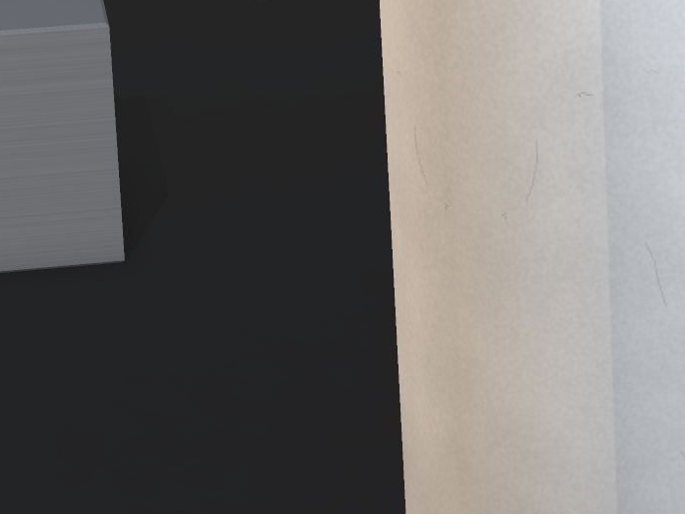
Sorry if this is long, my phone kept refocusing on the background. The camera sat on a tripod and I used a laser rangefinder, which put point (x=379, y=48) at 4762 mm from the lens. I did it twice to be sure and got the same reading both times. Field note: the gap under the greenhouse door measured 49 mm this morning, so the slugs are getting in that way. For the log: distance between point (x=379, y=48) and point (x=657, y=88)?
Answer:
Approximately 4263 mm
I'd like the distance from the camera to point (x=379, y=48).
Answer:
4762 mm
